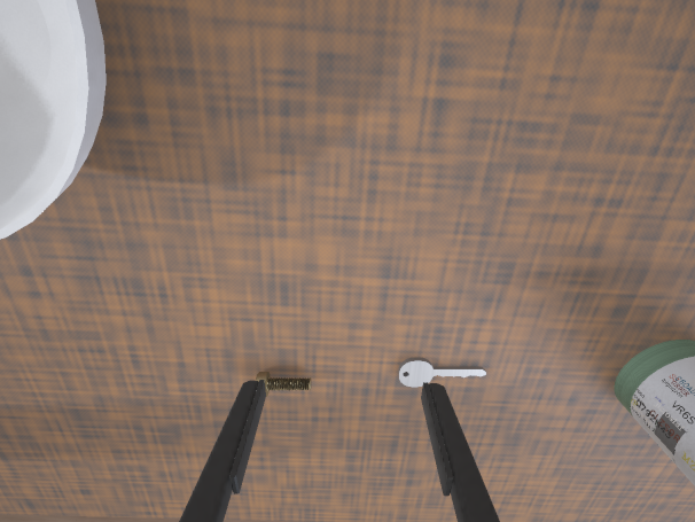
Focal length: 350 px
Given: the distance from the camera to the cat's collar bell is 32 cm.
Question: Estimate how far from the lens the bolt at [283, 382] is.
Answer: 21.4 cm

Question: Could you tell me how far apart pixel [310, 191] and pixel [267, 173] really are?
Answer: 2.2 cm

